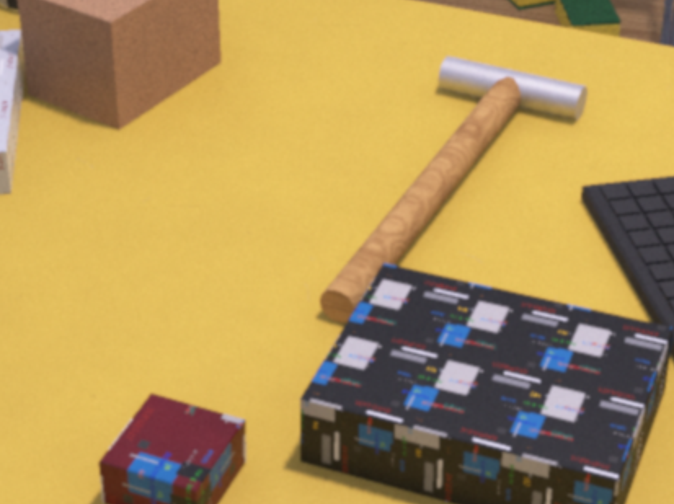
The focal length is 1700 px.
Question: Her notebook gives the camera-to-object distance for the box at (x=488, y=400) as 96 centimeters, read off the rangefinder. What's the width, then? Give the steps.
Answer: Distance from the camera ~ 96.0 cm, as given
Edge pixels: (330, 351), (646, 438)
Size in the image = sqrt((646 - 330)**2 + (438 - 351)**2) = 328 px
Actual size = distance from the camera * size in the image / focal length = 96.0 * 328 / 1700 = 18.5 cm
